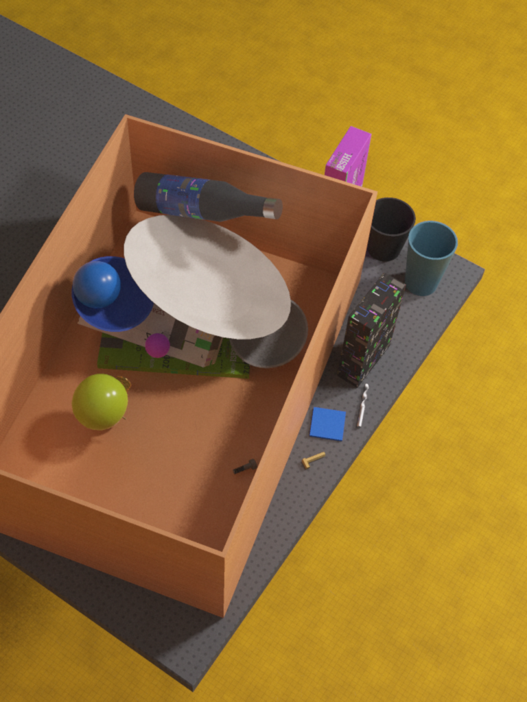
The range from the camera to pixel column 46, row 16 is 3.07 metres.
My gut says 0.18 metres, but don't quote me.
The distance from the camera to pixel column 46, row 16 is 3.07 metres.
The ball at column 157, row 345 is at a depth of 1.49 metres.
